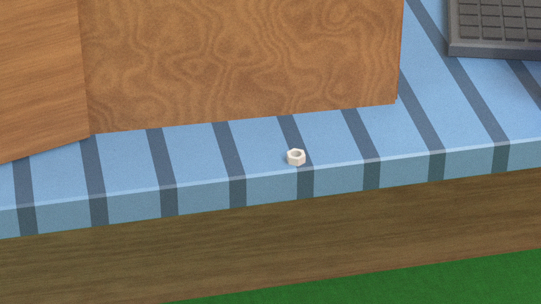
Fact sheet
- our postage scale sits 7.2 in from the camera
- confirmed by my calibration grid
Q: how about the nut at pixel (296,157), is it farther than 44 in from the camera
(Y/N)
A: N
